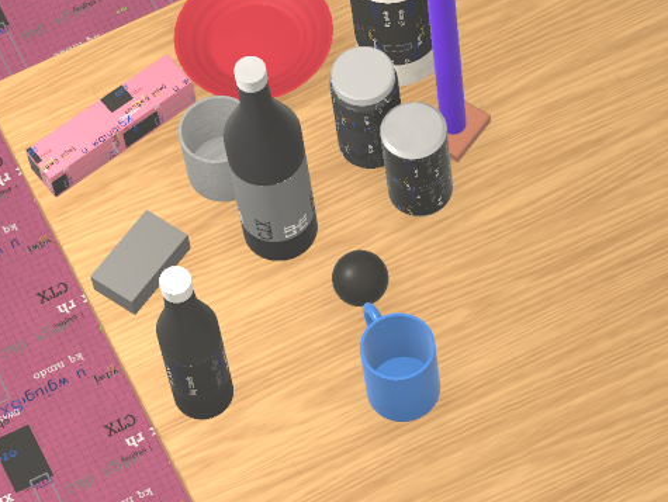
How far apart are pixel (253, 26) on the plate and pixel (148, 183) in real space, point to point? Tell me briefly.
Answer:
They're about 21 cm apart.
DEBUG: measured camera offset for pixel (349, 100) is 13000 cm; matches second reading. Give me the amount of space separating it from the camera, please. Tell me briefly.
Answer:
13000 cm can't be right. It looks like about 339 cm.
